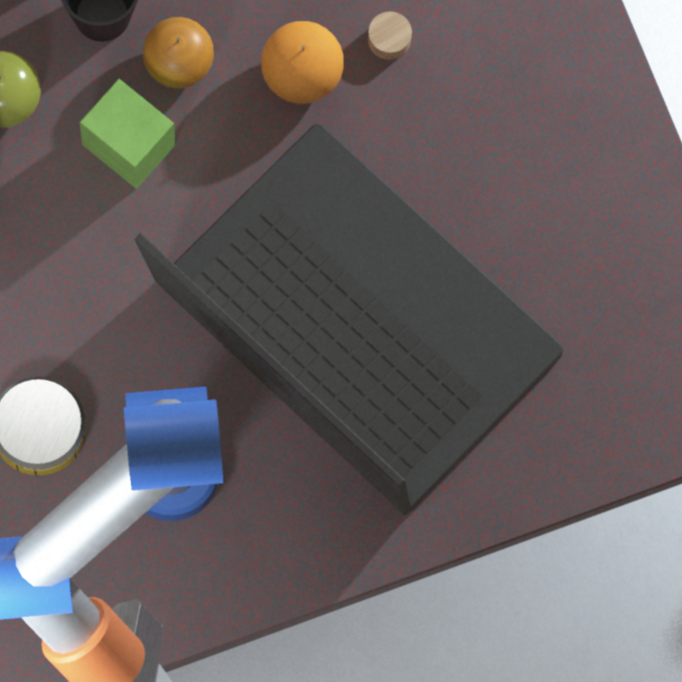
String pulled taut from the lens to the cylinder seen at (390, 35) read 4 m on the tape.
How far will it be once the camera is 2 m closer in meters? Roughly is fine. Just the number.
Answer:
2
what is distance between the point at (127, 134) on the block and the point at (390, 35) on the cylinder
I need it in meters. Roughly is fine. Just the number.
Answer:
0.3
